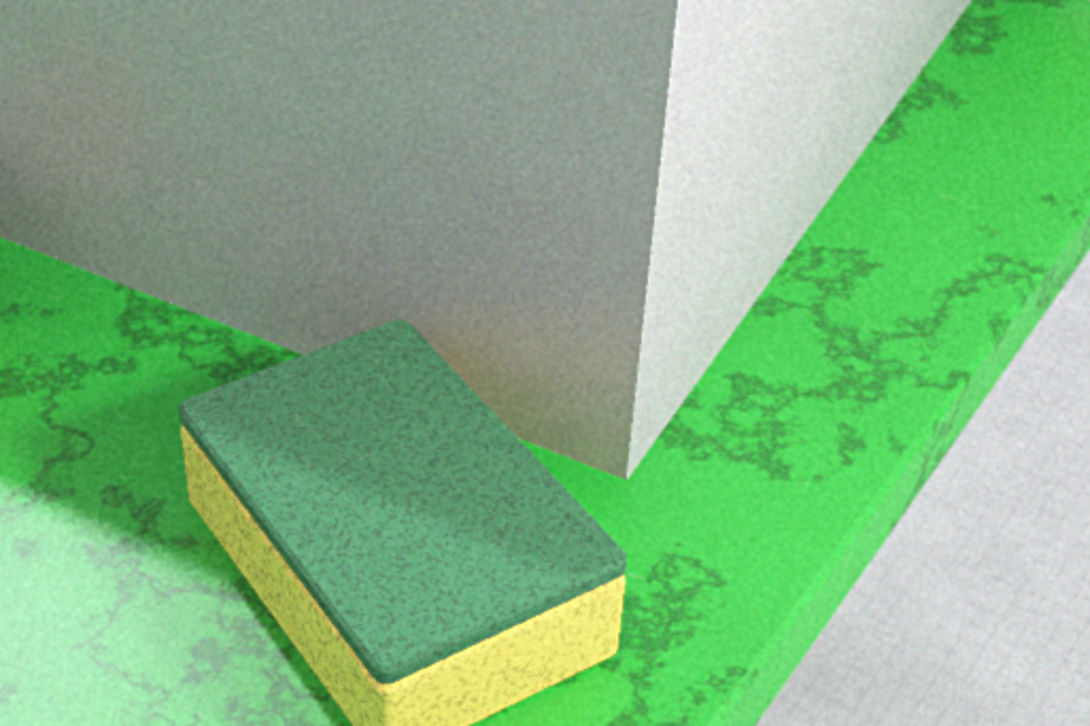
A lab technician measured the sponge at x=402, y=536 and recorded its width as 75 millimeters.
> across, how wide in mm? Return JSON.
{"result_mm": 75}
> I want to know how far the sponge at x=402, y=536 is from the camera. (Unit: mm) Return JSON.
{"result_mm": 439}
